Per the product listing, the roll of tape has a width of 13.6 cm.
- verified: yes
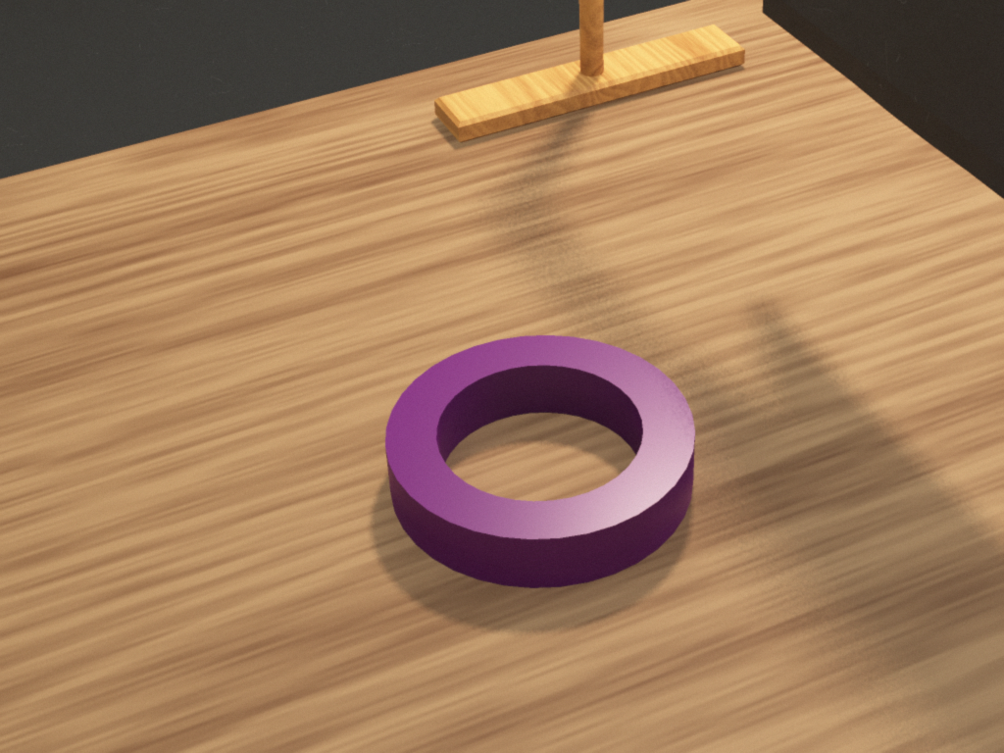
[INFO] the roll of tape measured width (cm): 13.6
